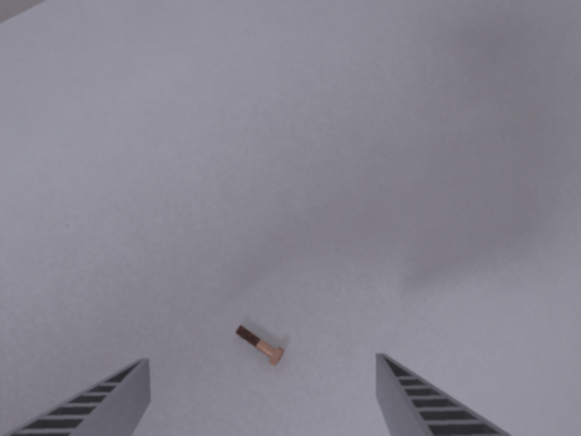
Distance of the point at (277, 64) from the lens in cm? 31.7
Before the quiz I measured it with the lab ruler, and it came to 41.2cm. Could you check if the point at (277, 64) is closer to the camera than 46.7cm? Yes
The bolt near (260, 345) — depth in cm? 27.3
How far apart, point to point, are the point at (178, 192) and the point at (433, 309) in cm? 19.5
